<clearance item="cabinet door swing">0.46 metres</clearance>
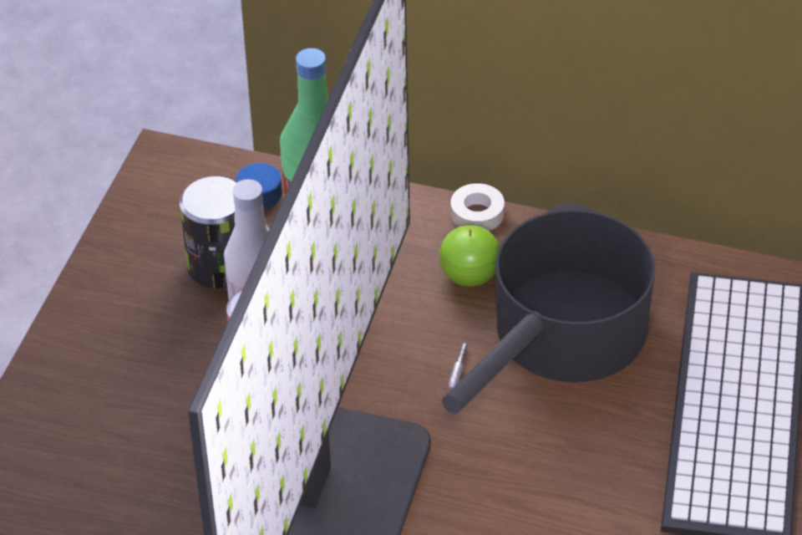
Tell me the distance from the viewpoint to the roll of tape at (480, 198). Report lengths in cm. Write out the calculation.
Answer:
Physical size ≈ 5.9 cm
Opposite edges: (451, 207), (503, 207)
Apparent size = 503 − 451 = 52 px
Focal length ≈ 2270 px
Depth = focal length × physical size / apparent size = 2270 × 5.9 / 52 = 257.6 cm
